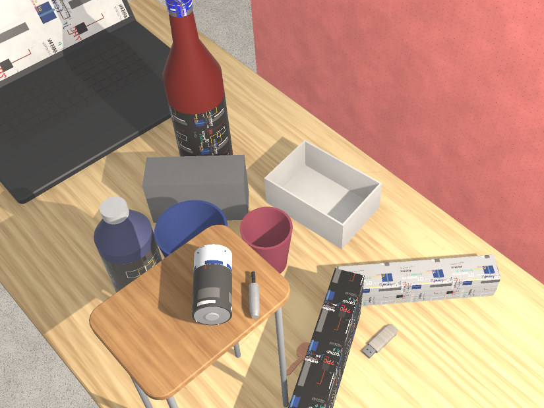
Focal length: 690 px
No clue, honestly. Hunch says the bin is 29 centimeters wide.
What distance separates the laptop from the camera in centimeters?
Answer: 112.8 centimeters
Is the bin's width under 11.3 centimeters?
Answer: no
